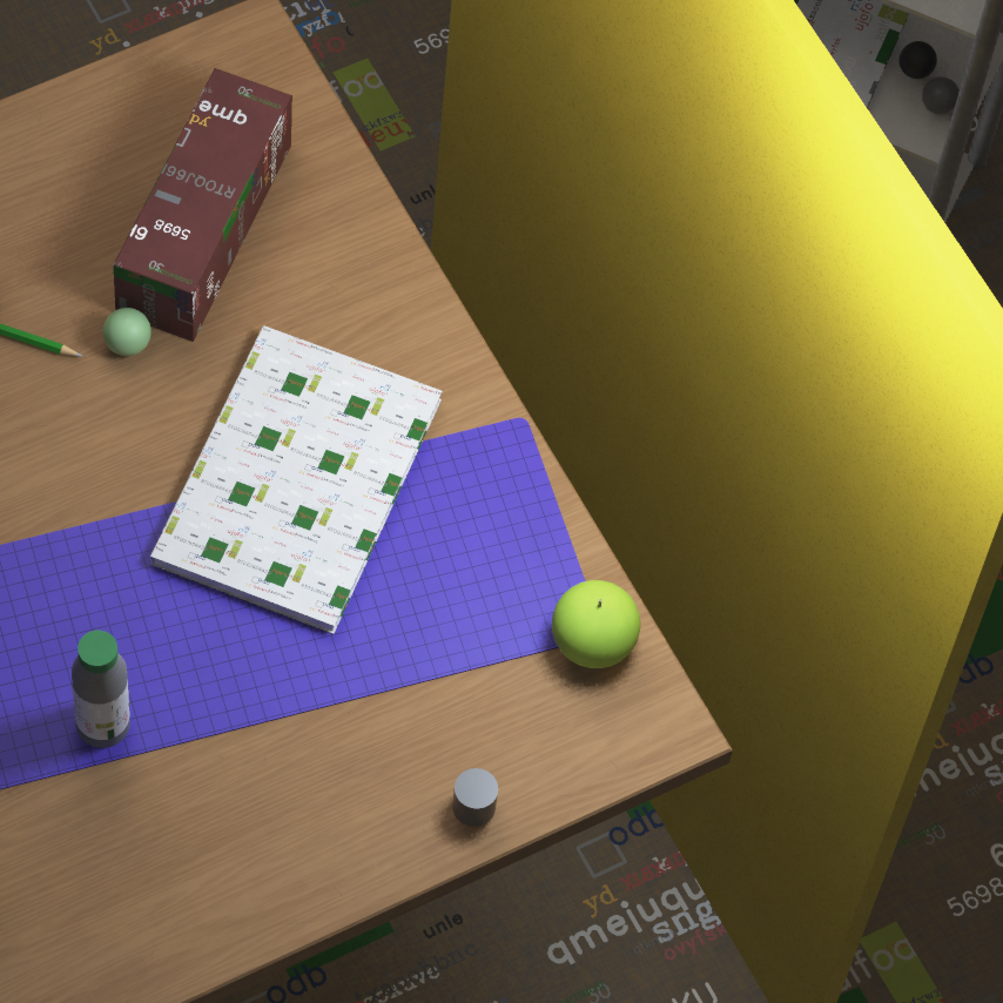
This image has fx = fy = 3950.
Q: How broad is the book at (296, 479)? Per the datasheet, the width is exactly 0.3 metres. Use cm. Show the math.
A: True size = 30.0 cm (your figure)
There's nothing to calculate: the width is 30.0 cm.
